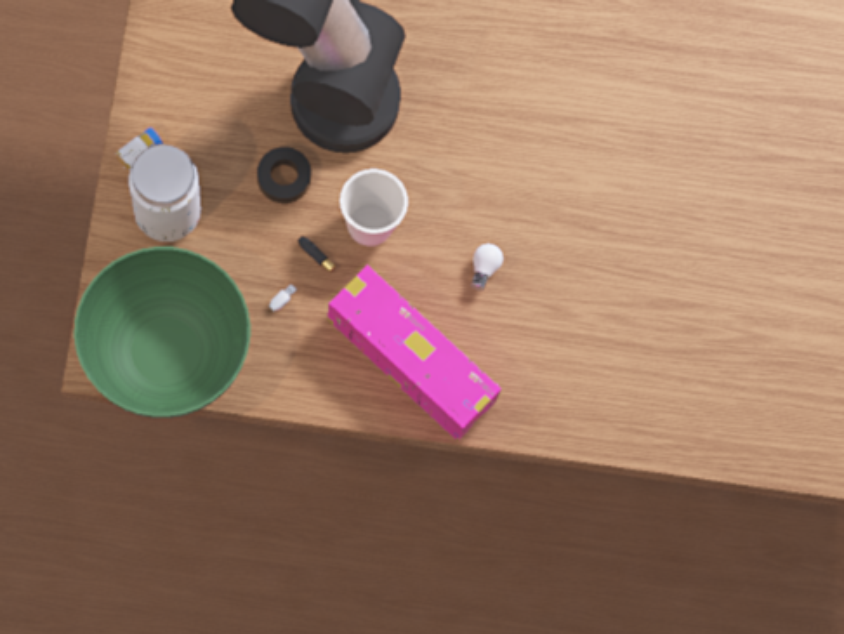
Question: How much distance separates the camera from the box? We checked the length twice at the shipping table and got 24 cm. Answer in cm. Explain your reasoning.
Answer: Actual size ≈ 24.0 cm (given)
Edge pixels: (344, 289), (480, 415)
Size in pixels = √((480 - 344)² + (415 - 289)²) = 185 px
Focal length ≈ 2050 px
Depth = focal length · actual size / size in pixels = 2050 · 24.0 / 185 = 265.9 cm
